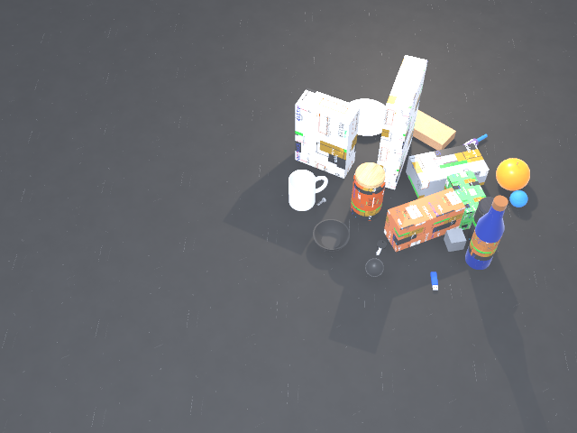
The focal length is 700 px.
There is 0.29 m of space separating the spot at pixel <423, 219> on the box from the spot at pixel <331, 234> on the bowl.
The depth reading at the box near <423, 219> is 2.07 m.
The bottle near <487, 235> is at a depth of 1.96 m.
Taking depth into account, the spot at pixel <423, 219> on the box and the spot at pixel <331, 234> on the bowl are 0.29 m apart.
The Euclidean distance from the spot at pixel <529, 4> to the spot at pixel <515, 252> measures 1.22 m.
